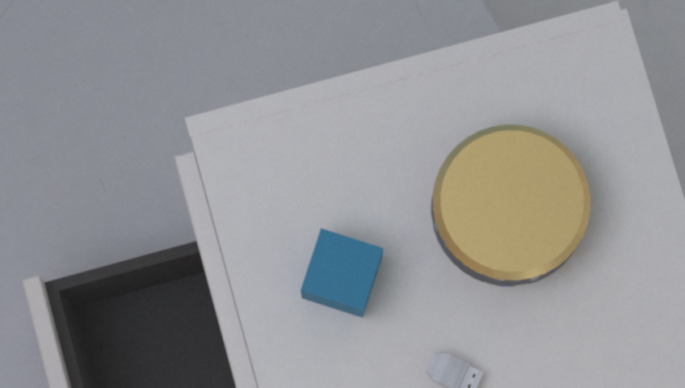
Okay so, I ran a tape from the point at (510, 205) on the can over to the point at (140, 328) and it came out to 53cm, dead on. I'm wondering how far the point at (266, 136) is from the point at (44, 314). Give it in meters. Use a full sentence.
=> Going straight from the point at (44, 314) to the point at (266, 136) covers 0.35 m.
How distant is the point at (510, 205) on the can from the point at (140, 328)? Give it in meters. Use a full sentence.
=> Taking depth into account, the point at (510, 205) on the can and the point at (140, 328) are 0.53 m apart.
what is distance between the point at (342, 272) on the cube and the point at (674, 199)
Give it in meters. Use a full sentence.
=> The point at (342, 272) on the cube and the point at (674, 199) are 0.2 m apart.
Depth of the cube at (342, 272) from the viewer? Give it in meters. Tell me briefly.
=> The cube at (342, 272) is at a depth of 1.36 m.
